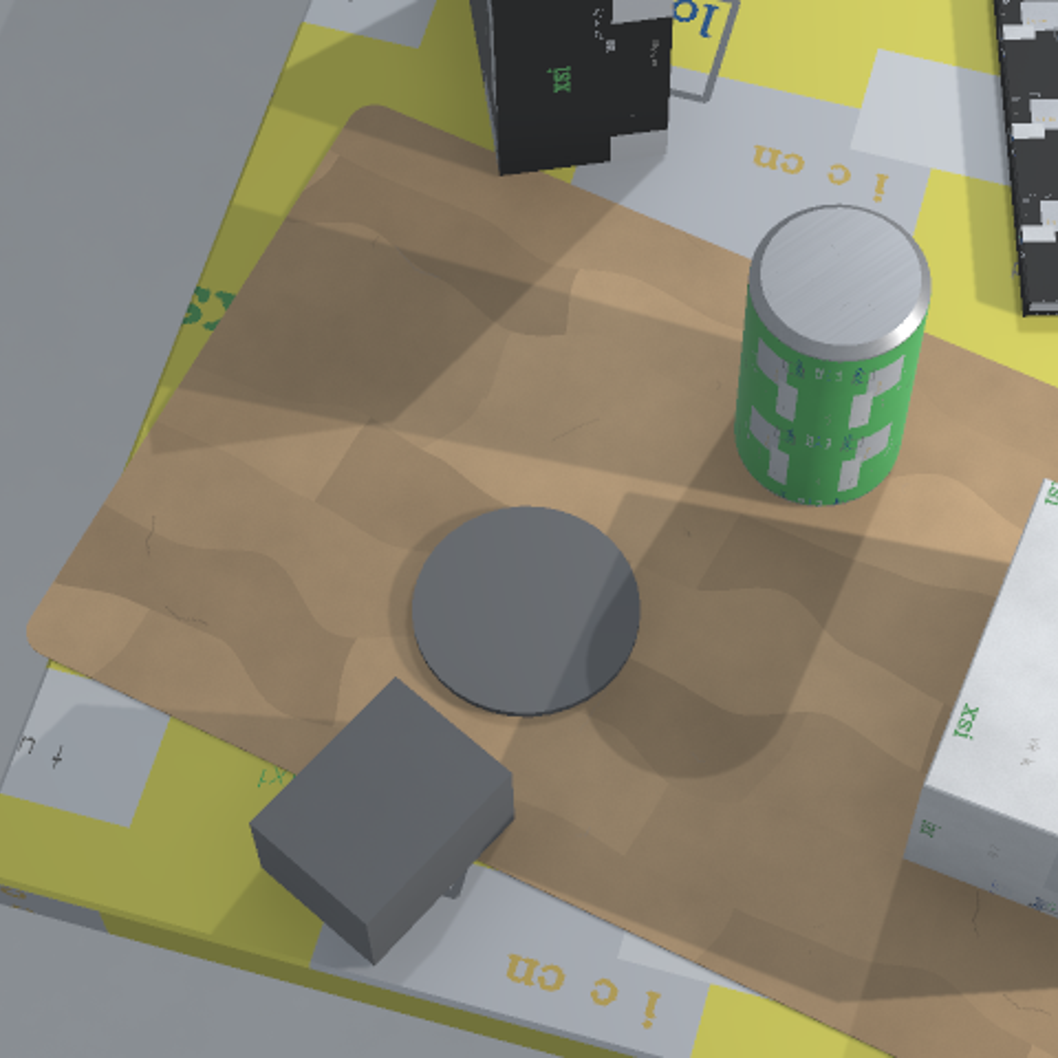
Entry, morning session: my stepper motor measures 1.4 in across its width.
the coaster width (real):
3.4 in.
